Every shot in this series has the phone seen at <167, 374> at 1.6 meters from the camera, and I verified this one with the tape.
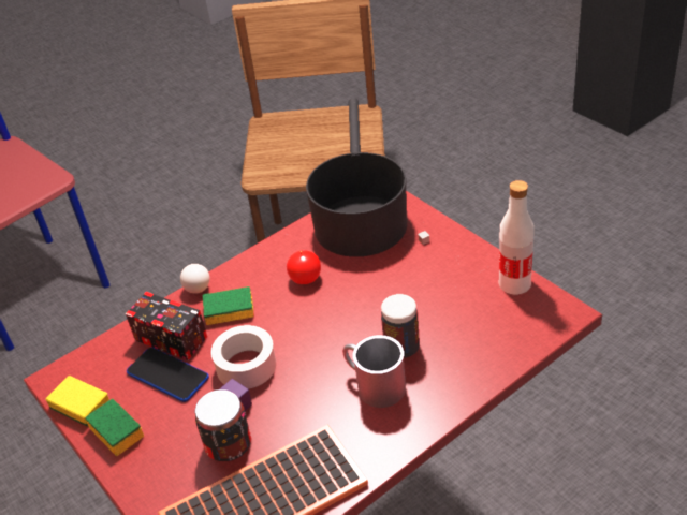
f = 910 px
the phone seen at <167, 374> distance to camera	1.6 meters
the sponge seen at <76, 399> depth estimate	1.55 meters
